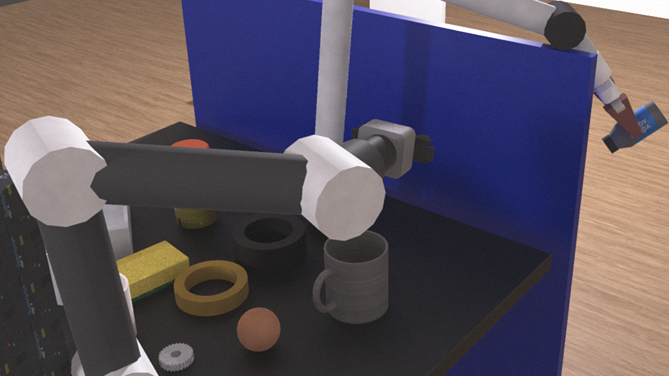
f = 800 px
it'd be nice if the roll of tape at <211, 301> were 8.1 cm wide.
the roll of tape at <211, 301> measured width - 10.3 cm.
